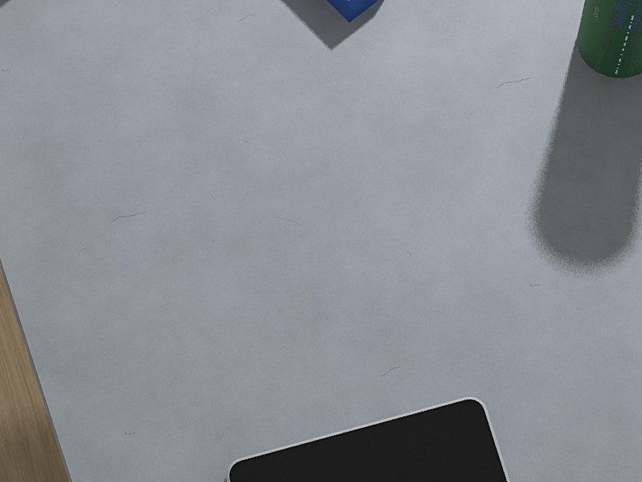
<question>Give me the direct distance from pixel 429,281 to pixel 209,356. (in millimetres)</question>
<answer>139</answer>
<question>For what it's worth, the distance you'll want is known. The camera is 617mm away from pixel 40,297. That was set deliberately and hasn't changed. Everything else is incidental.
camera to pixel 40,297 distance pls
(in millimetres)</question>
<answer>617</answer>
